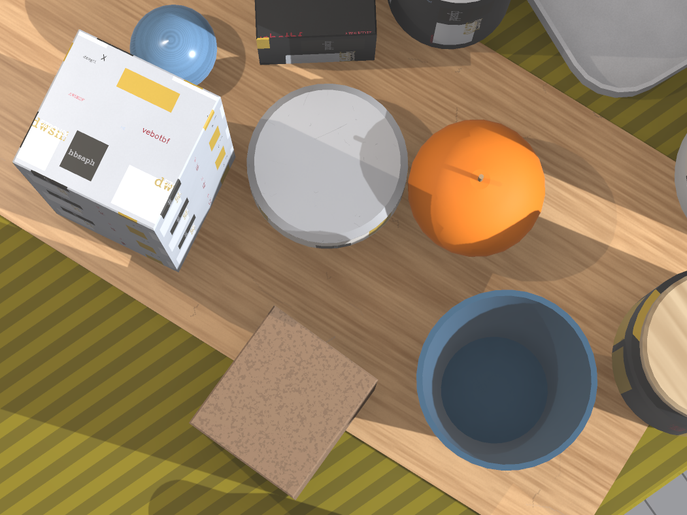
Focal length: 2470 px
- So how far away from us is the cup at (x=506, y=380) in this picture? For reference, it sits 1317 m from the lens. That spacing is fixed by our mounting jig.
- It looks closer to 1317 millimeters, so I'd double-check that 1317 m.
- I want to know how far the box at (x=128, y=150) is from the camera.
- 1141 millimeters or so.
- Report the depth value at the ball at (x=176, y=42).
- Approximately 1293 millimeters.
